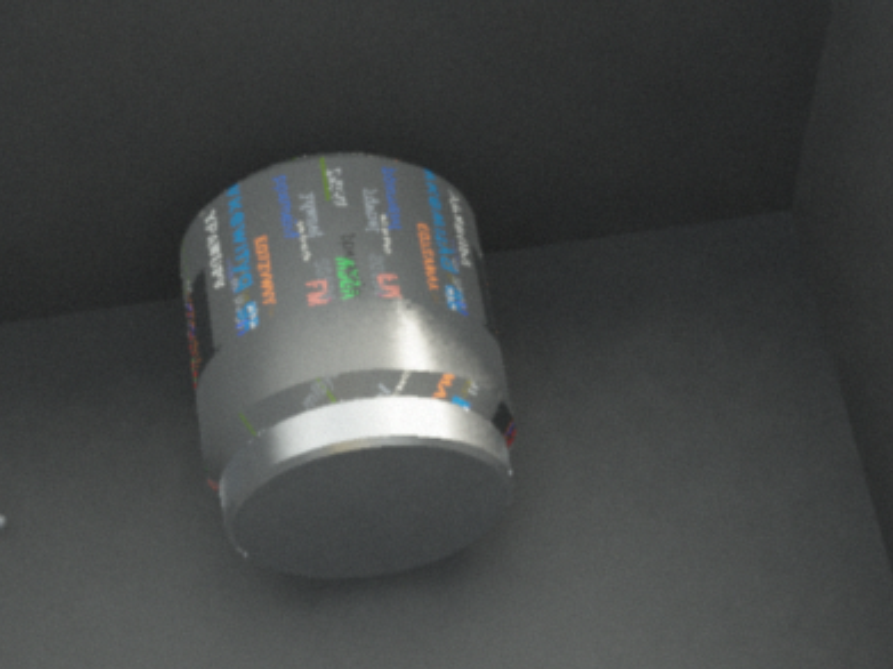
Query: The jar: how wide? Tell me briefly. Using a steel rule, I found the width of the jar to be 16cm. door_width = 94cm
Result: 16cm wide.
